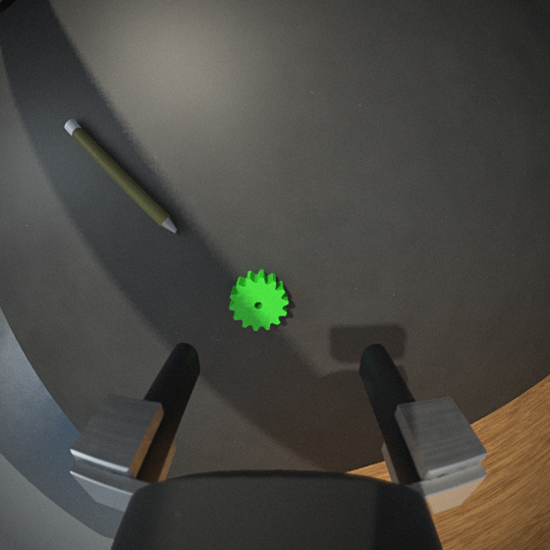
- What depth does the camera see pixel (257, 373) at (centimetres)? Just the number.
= 23.2
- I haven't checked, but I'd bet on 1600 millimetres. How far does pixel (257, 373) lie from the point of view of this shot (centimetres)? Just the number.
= 23.2
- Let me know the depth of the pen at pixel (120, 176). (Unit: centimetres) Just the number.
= 16.4
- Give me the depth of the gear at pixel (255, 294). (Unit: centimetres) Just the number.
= 18.8
